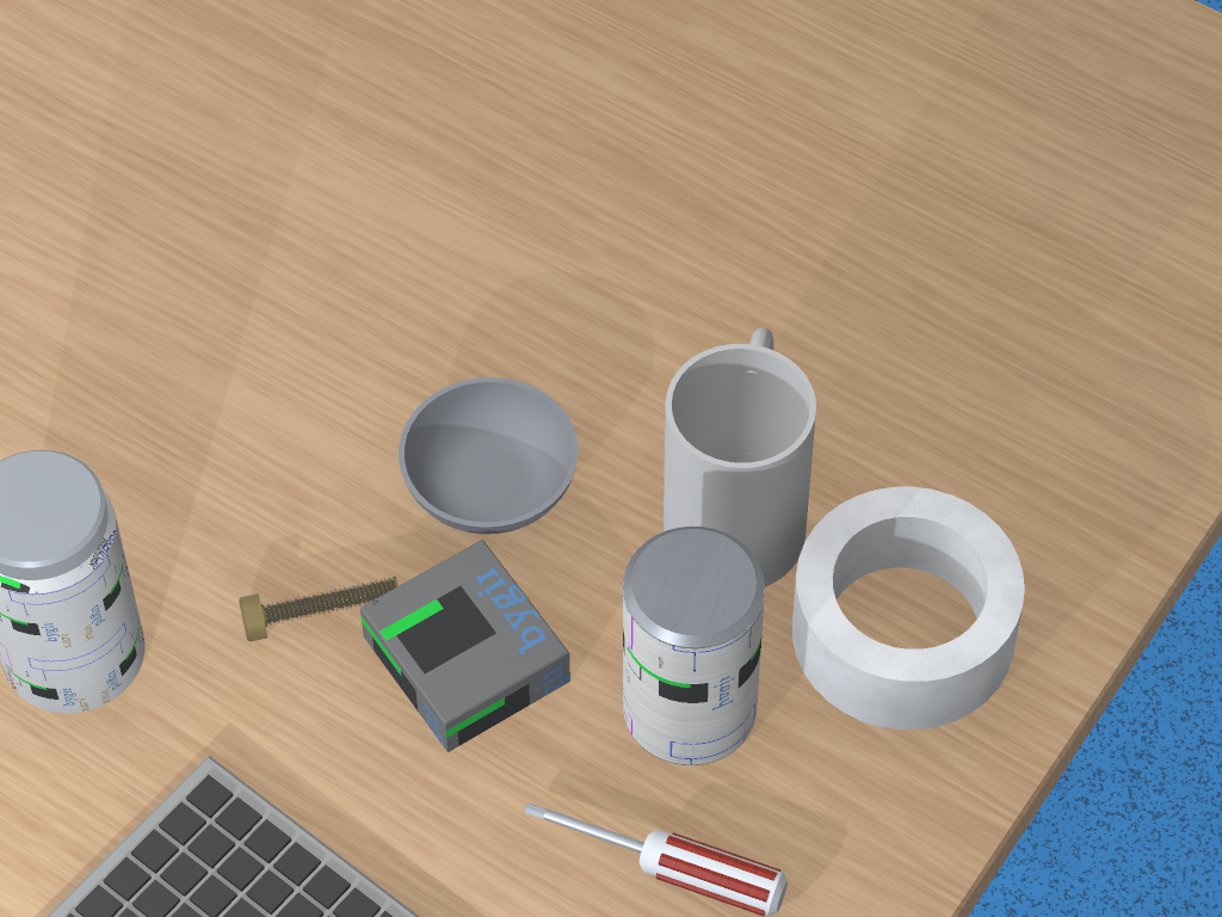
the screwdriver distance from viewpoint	159 cm
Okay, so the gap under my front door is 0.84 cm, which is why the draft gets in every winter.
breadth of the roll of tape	11 cm
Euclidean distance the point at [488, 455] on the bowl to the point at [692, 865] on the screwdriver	27 cm
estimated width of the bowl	9 cm
